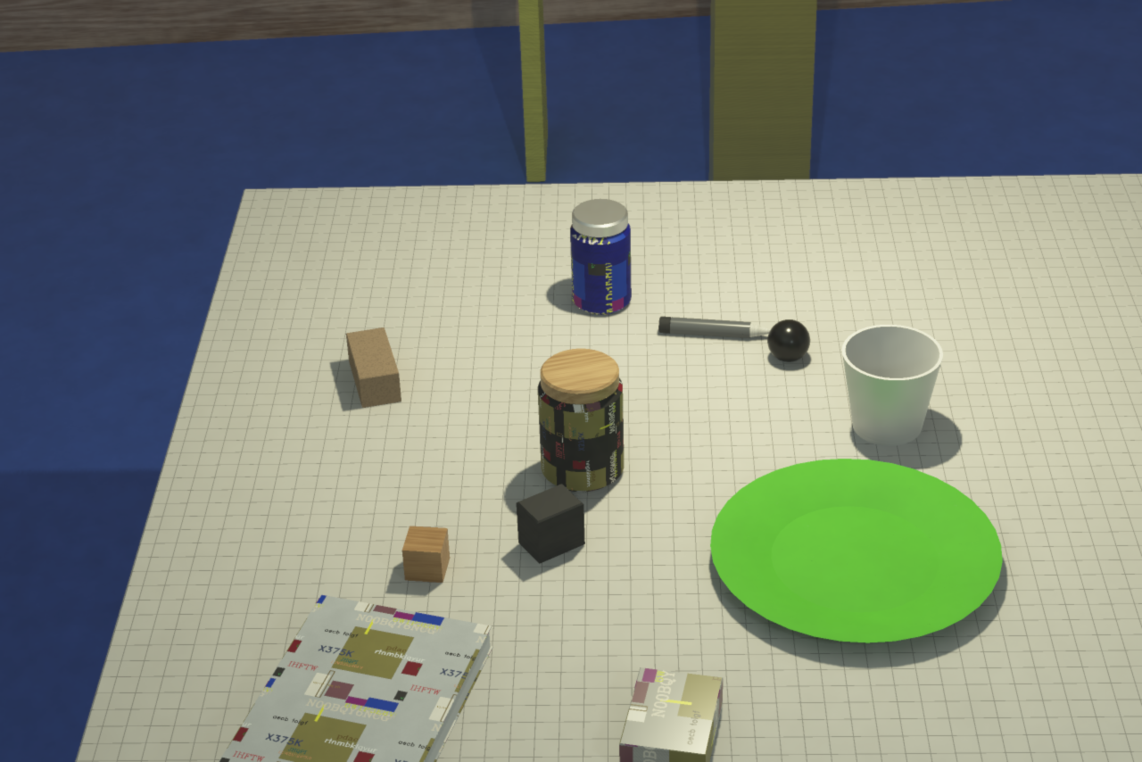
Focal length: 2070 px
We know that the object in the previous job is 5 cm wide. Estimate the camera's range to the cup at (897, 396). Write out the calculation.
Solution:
True size ≈ 7.8 cm
Edge pixels: (847, 385), (933, 385)
Apparent size = 933 - 847 = 86 px
Depth = focal length × true size / apparent size = 2070 × 7.8 / 86 = 187.7 cm
